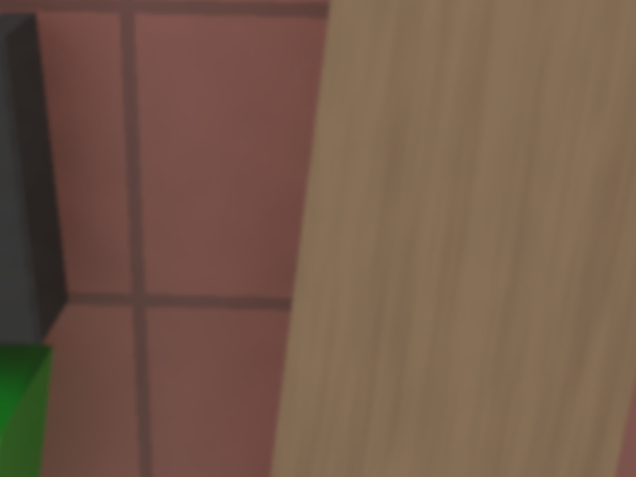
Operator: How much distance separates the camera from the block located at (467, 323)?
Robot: Around 21.7 cm.
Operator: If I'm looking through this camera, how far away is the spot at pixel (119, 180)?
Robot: Maybe 28.6 cm.
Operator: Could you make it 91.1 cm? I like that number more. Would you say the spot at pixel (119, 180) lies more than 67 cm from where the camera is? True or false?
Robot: false
